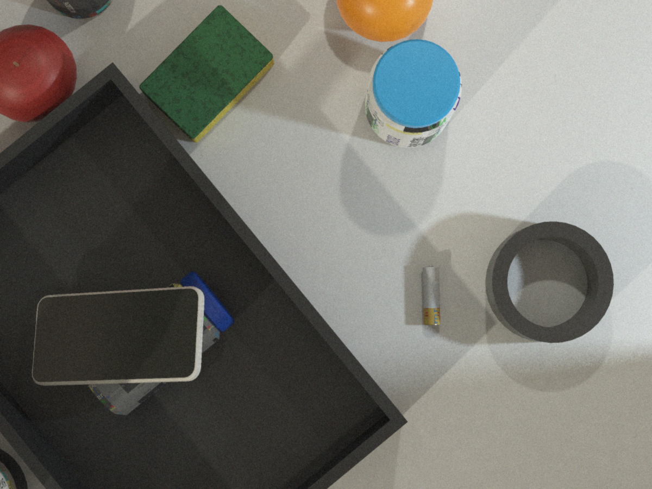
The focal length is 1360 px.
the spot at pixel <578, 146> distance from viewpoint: 1.184 m
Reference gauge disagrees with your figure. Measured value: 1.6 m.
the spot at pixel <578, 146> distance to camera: 1.6 m
